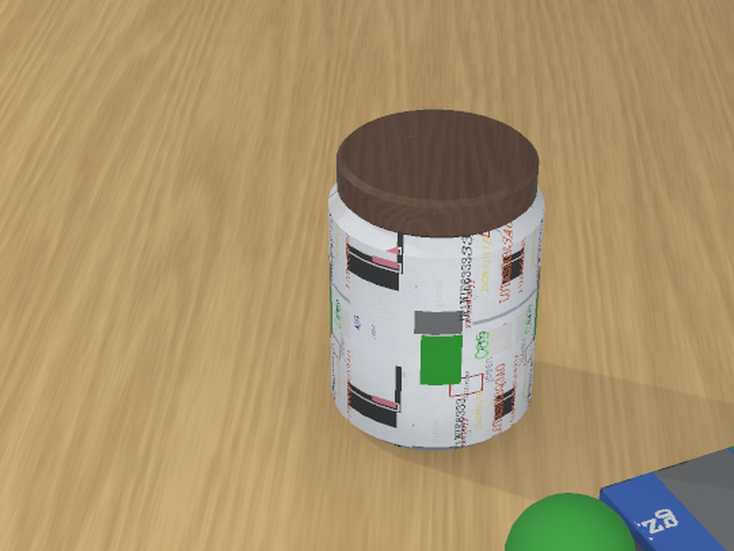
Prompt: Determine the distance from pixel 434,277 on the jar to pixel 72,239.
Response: Approx. 238 millimeters

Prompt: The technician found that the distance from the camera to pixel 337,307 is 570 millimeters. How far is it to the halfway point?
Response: 285 millimeters

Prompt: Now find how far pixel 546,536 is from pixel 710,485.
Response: Approx. 71 millimeters

